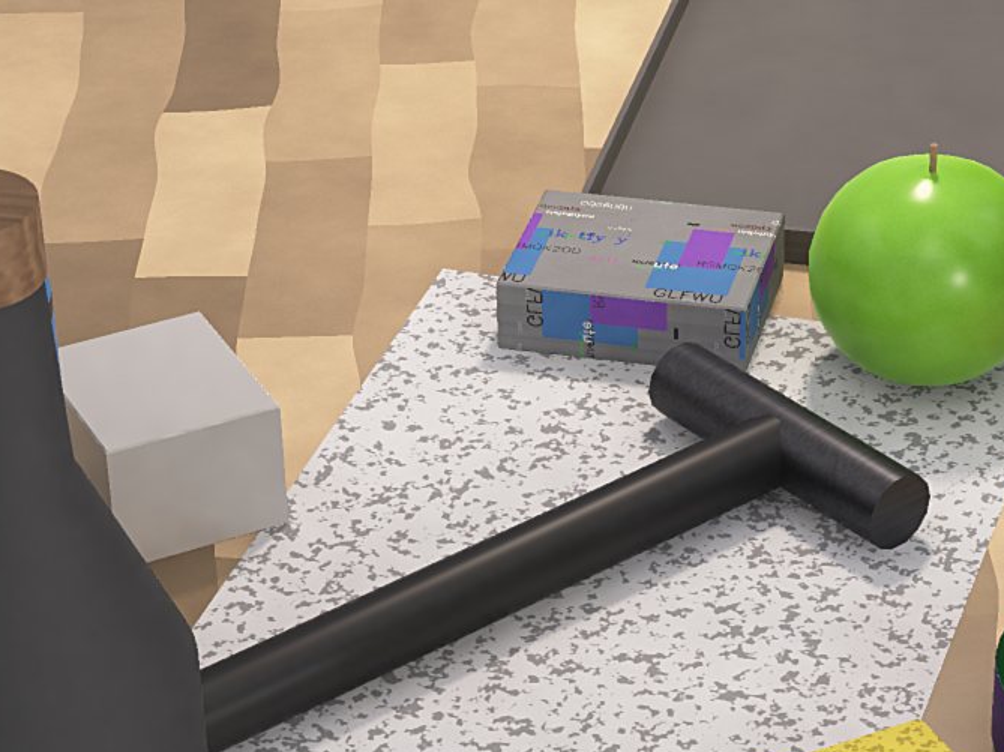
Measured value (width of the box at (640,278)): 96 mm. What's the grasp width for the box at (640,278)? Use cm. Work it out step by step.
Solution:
Real size = 9.6 cm (from the question)
No estimate is needed, so the answer is 9.6 cm.
